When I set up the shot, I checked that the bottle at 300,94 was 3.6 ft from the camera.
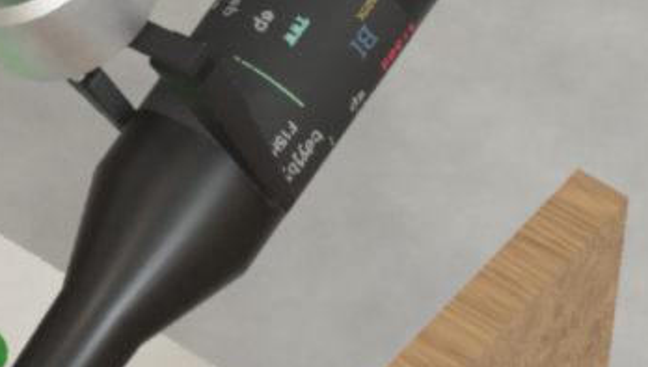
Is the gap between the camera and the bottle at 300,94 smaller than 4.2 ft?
Yes

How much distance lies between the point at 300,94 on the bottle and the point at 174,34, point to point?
0.2 ft

